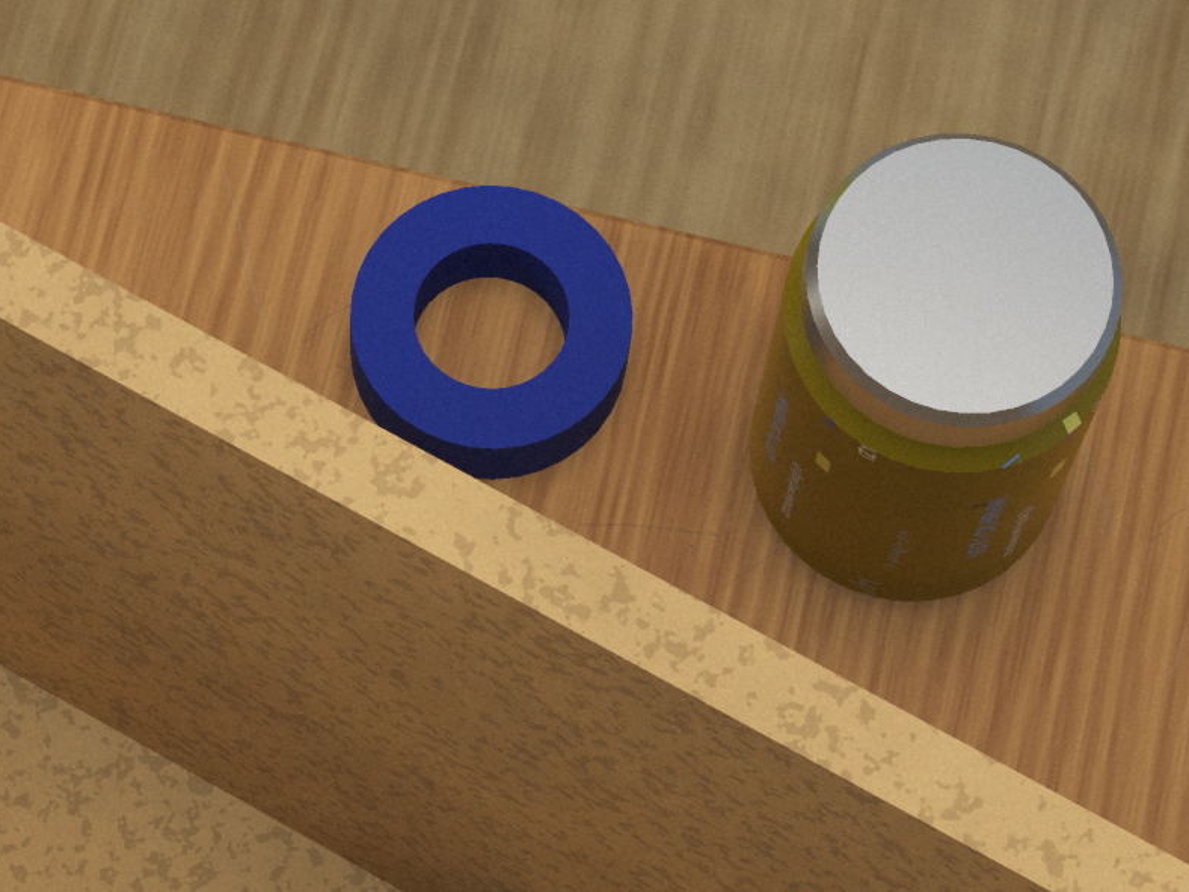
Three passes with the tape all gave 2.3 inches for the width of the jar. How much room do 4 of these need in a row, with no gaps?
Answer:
9.2 inches
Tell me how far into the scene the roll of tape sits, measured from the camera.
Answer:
35.2 inches
